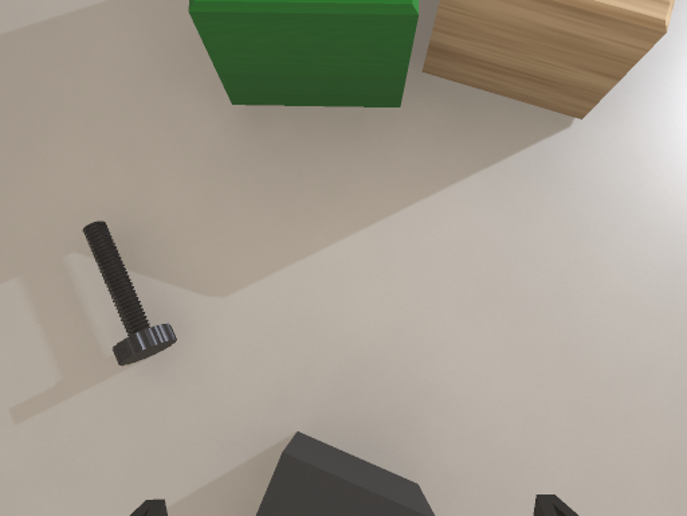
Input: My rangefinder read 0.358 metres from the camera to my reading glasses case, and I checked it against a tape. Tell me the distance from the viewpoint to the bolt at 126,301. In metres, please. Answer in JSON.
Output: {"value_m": 0.139}
